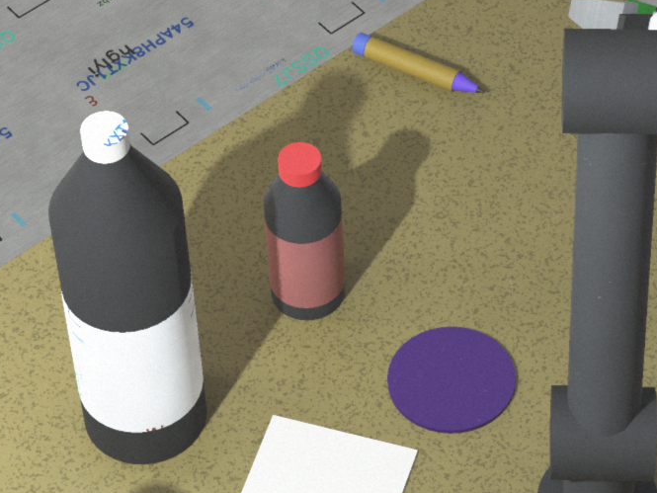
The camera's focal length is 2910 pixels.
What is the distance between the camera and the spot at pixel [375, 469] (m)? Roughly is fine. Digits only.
2.1
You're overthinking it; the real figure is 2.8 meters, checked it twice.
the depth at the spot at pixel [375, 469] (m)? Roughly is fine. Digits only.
2.8
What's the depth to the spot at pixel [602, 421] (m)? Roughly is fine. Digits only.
2.6
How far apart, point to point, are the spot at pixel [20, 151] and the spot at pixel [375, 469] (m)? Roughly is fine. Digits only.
1.5
